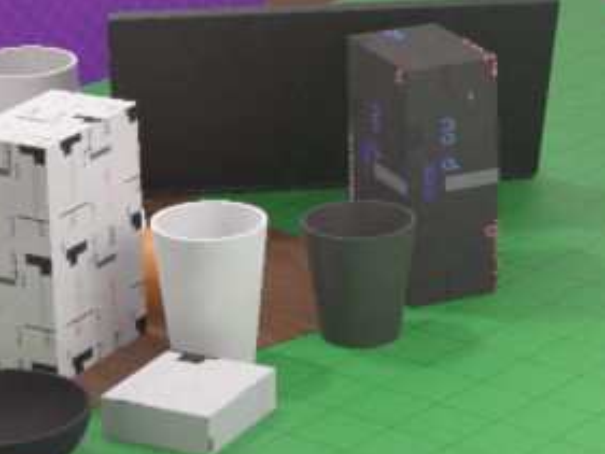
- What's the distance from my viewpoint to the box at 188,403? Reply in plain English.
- Measured from the camera, the box at 188,403 is 1.84 meters away.
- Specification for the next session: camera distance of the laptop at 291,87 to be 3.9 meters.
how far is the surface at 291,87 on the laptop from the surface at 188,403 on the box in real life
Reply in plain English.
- The vector from the surface at 188,403 on the box to the surface at 291,87 on the laptop has a length of 0.41 meters.
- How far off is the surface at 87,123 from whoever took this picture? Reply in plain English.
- The depth of the surface at 87,123 is 1.93 meters.
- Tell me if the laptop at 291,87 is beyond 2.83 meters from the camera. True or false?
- False.
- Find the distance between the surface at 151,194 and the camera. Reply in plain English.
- The surface at 151,194 is at a depth of 2.28 meters.
